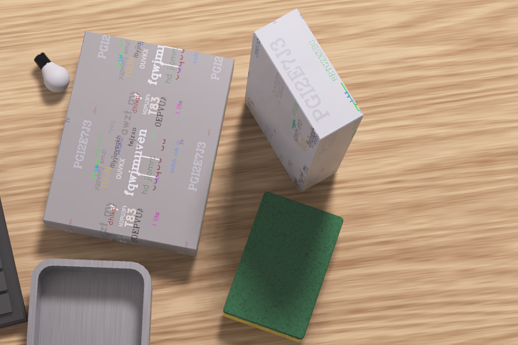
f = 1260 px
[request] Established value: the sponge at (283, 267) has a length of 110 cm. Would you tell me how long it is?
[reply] That 110 cm doesn't fit this picture. I'd estimate 111 mm.
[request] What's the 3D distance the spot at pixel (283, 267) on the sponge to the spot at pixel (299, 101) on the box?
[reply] 181 mm
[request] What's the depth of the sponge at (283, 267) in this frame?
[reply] 1045 mm
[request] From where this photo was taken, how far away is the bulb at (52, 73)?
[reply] 1081 mm
